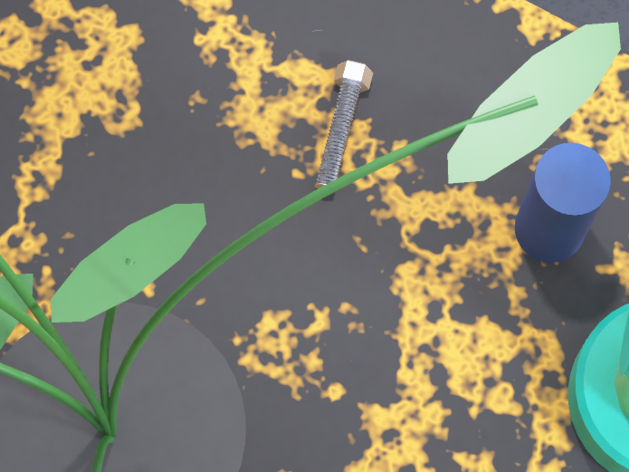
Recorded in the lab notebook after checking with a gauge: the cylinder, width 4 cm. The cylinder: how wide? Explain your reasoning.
Physical span = 4.0 cm (as stated)
No estimate is needed, so the answer is 4.0 cm.
